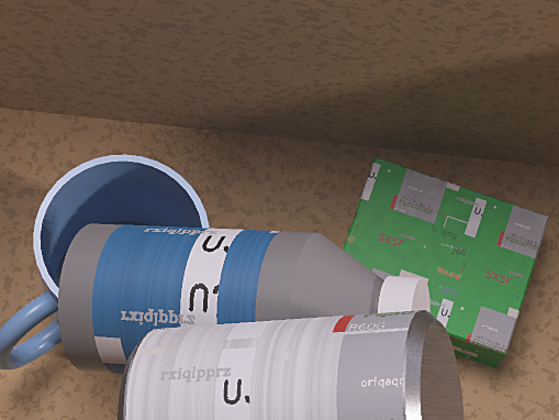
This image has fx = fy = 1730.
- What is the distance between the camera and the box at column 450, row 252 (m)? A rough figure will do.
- 0.82m
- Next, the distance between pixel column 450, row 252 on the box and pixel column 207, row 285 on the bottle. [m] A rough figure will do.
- 0.19m
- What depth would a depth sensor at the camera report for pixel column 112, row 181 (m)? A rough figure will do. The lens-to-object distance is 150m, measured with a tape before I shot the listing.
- About 0.79m, going by the photo. Is 150m a typo?
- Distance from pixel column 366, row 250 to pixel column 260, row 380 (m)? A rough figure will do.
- 0.23m
